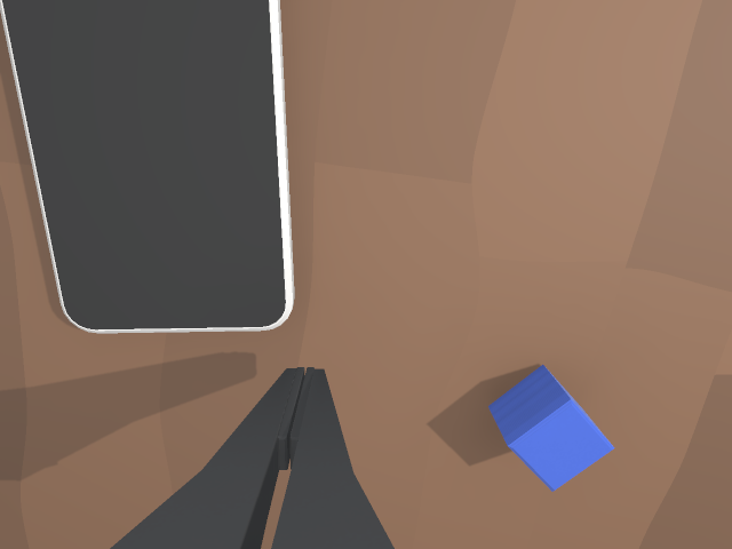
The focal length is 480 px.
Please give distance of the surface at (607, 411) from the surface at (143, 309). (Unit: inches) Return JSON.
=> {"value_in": 6.3}
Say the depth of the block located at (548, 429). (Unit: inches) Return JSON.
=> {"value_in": 5.7}
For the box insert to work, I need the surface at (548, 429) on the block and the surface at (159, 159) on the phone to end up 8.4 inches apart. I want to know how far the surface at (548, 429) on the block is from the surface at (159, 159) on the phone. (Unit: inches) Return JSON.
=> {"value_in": 5.4}
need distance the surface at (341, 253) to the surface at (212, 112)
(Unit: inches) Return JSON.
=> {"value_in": 2.1}
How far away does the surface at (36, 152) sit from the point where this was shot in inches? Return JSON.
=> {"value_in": 5.2}
